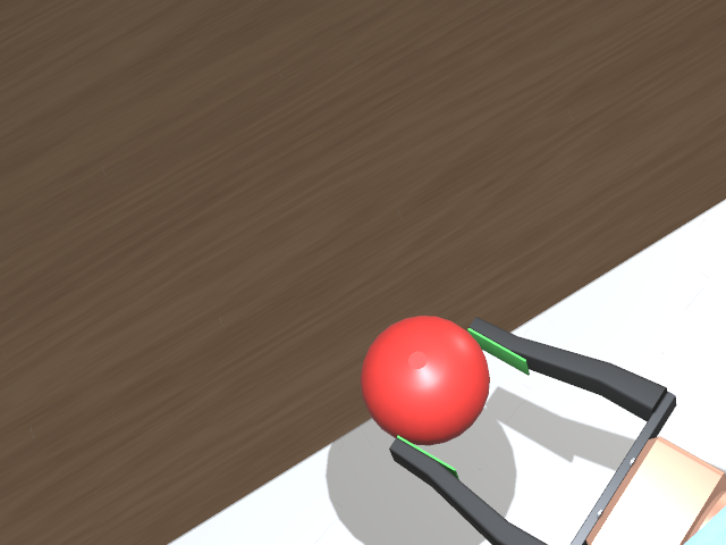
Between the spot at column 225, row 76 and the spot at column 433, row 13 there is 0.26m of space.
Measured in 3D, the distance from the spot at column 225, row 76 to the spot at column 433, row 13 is 0.26m.
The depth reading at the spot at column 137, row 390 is 2.68m.
